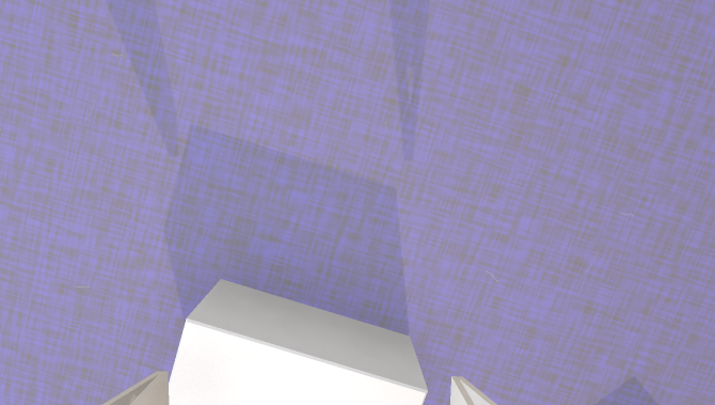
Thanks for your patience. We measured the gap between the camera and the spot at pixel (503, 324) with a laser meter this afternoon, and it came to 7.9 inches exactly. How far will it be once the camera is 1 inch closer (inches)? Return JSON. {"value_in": 6.9}
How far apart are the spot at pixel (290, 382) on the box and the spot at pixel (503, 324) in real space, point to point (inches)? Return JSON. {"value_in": 4}
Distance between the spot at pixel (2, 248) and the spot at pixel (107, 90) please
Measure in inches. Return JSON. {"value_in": 3.4}
